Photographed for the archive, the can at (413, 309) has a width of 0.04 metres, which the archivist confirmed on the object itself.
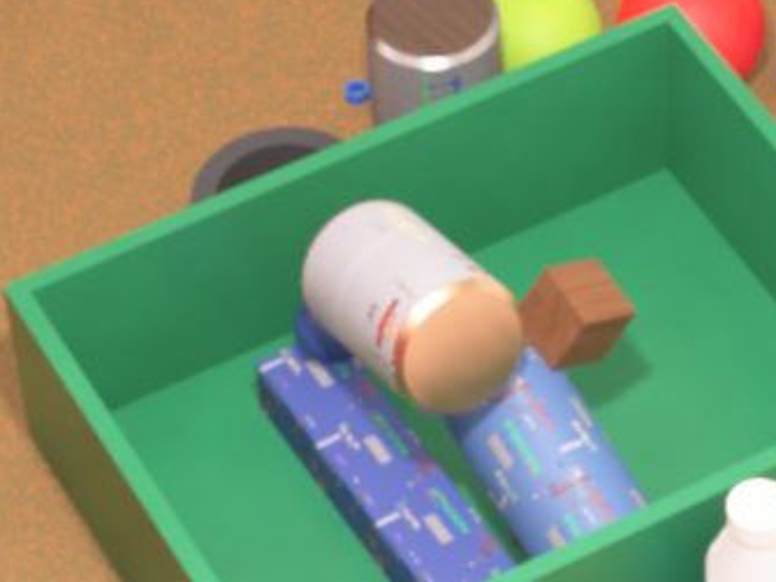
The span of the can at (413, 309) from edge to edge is 0.04 metres.
